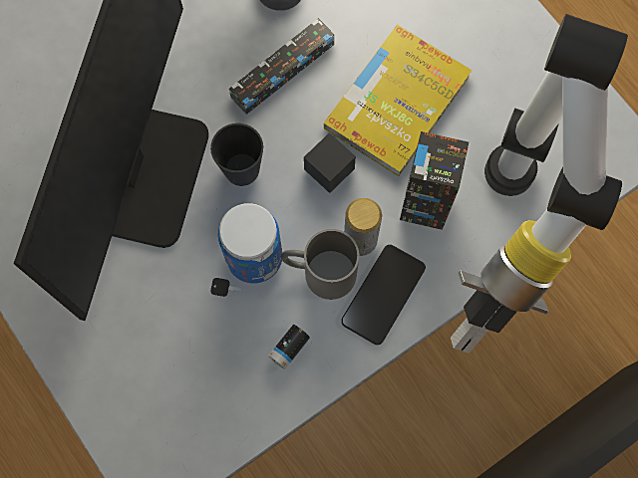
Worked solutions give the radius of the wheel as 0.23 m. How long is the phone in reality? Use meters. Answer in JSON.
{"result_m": 0.15}
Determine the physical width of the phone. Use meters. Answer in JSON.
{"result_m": 0.07}
